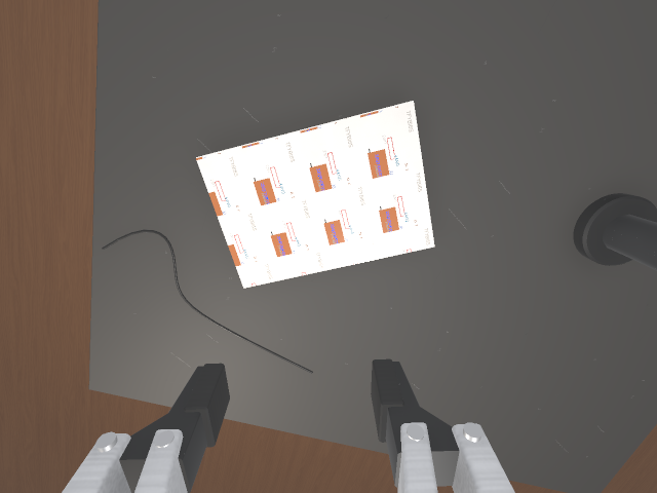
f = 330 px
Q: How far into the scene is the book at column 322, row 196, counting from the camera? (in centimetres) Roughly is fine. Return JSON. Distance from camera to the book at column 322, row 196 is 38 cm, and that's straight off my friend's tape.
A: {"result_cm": 38}
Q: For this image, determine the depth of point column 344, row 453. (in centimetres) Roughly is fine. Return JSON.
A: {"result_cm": 152}
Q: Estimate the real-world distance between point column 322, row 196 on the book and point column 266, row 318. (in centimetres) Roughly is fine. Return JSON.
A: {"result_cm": 21}
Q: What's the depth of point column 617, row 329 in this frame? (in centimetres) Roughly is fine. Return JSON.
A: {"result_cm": 47}
